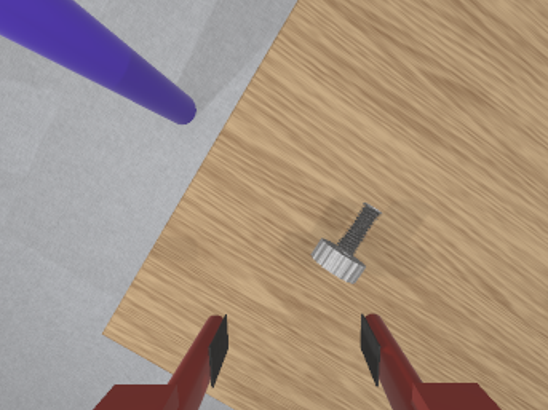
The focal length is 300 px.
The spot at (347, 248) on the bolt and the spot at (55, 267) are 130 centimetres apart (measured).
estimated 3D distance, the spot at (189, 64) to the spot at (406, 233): 101.8 centimetres
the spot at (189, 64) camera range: 110.6 centimetres
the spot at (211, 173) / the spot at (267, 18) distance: 93.6 centimetres
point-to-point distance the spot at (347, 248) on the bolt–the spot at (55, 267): 130 centimetres
